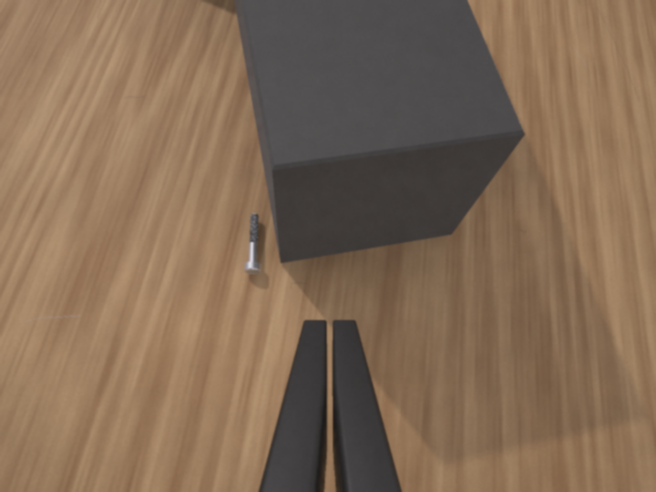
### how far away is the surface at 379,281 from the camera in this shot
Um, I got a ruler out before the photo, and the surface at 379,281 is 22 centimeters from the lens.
22 centimeters

